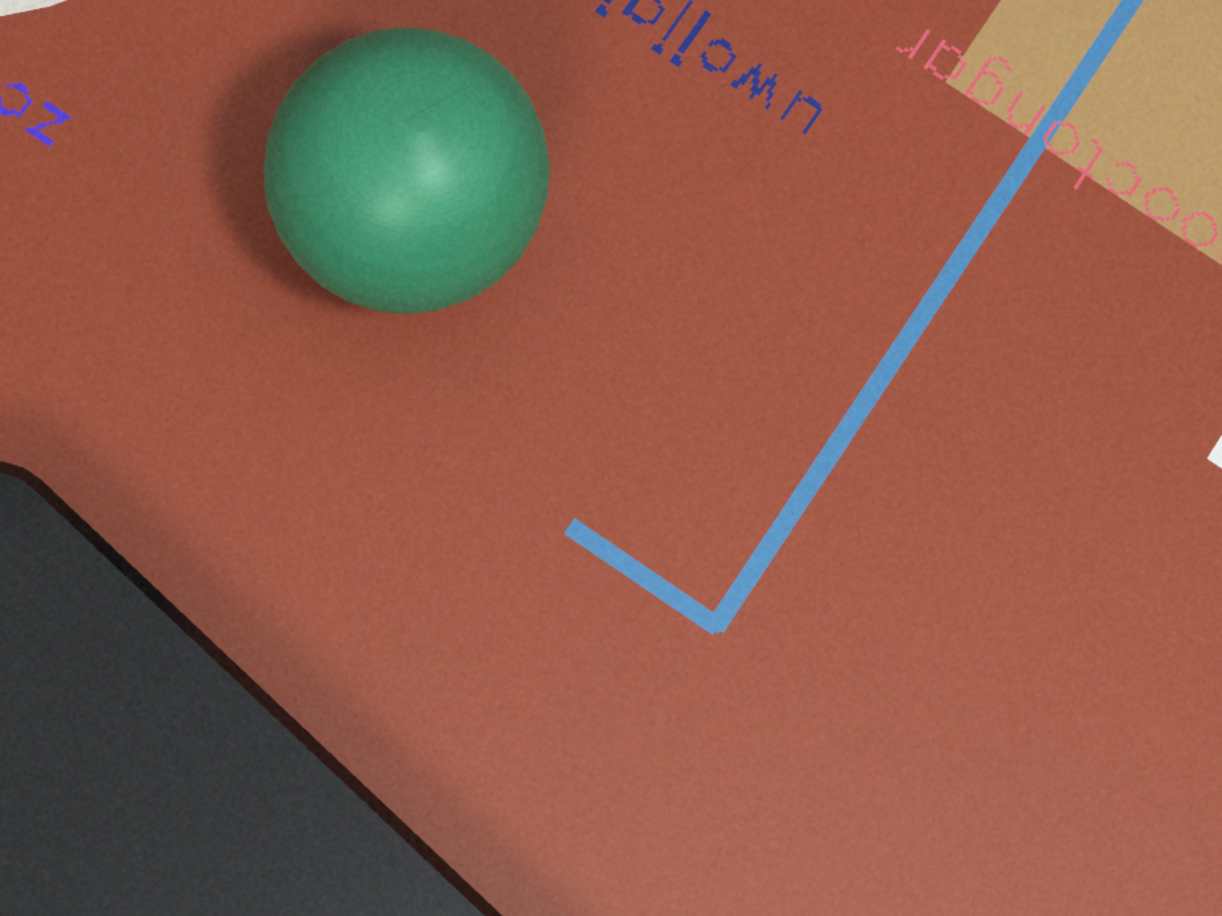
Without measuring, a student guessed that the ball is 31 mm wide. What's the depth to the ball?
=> roughly 459 mm
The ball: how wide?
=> roughly 39 mm
